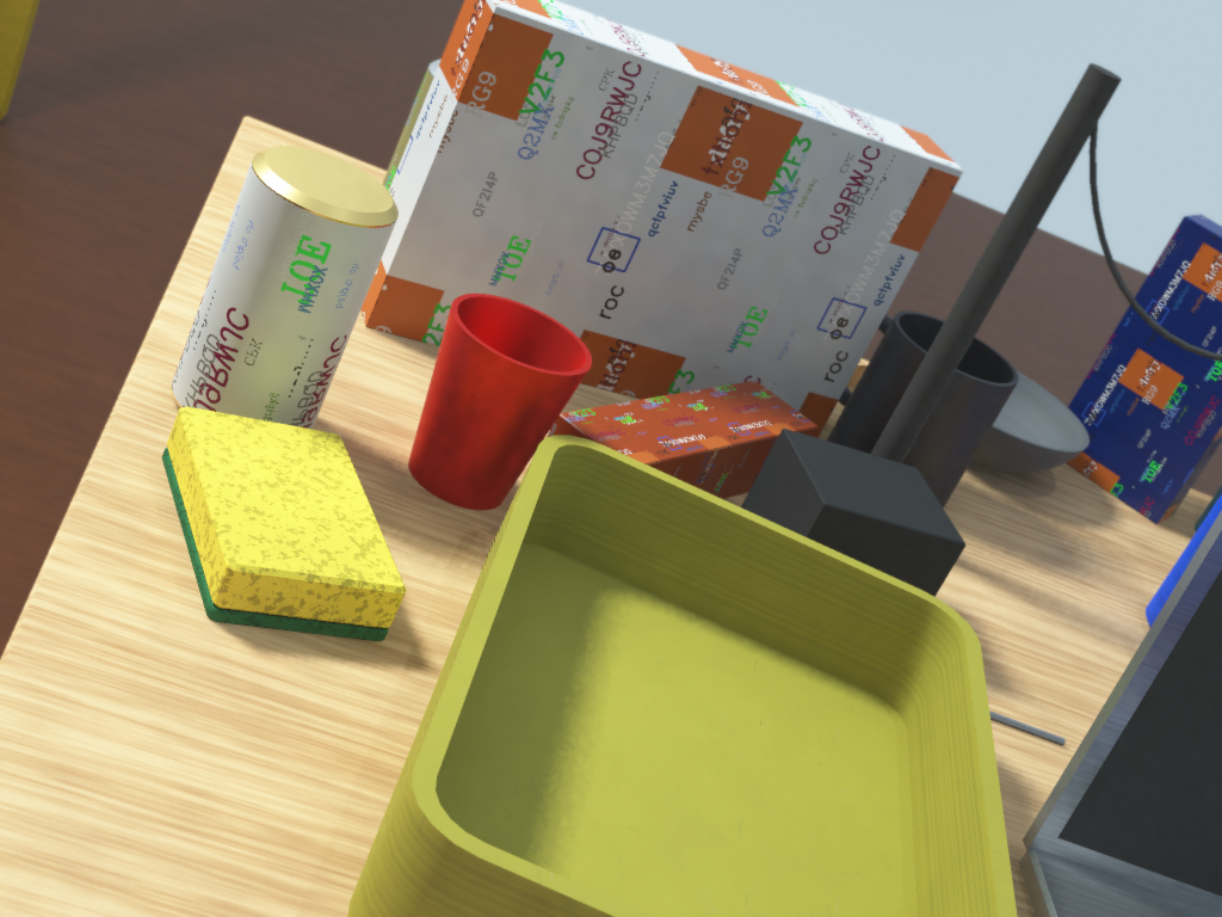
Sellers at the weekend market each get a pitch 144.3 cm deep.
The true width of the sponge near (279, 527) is 8.3 cm.
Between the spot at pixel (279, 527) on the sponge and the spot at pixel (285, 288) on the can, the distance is 11.4 cm.
